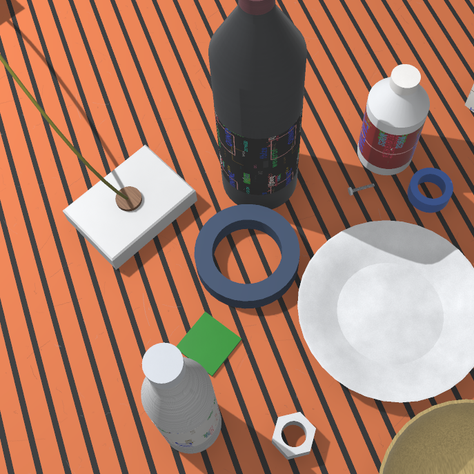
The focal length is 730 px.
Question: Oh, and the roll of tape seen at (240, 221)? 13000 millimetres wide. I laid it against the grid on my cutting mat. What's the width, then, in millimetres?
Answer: Roughly 113 millimetres. The 13000 millimetres figure must have the wrong number or unit.

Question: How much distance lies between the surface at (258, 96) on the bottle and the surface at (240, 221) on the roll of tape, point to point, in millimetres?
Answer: 207 millimetres.

